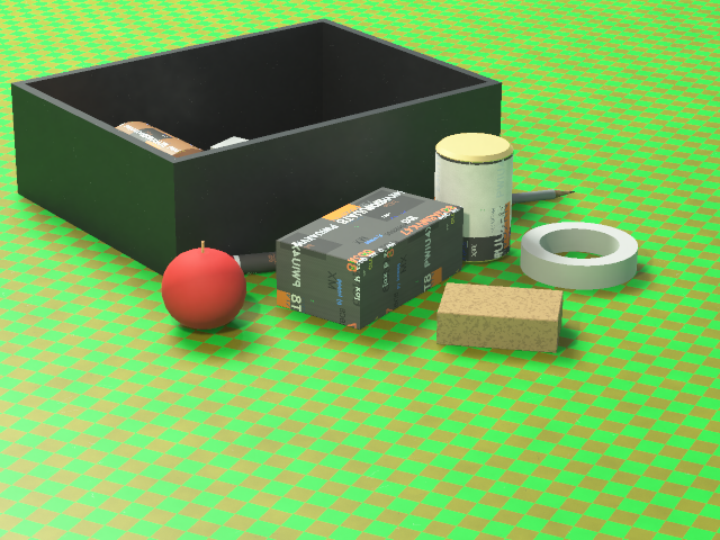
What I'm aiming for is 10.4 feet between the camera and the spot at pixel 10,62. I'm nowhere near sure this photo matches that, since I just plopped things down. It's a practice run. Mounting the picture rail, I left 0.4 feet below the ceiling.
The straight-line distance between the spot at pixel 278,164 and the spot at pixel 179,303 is 0.7 feet.
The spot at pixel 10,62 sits 8.3 feet from the camera.
